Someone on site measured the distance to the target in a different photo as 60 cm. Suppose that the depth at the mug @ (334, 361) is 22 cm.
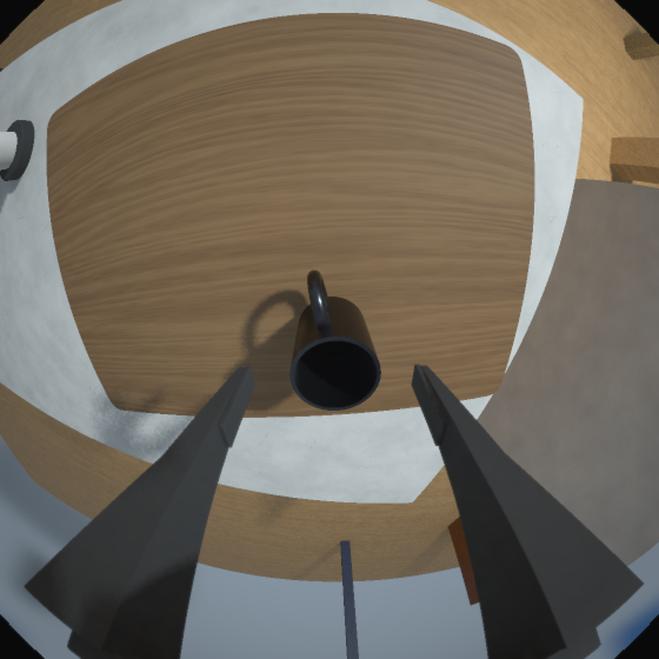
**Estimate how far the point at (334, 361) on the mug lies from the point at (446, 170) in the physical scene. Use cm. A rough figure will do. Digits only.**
18

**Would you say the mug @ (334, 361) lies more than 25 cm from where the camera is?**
No

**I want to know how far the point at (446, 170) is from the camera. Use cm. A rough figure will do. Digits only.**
17

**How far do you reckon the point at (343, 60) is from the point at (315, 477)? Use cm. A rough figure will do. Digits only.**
43

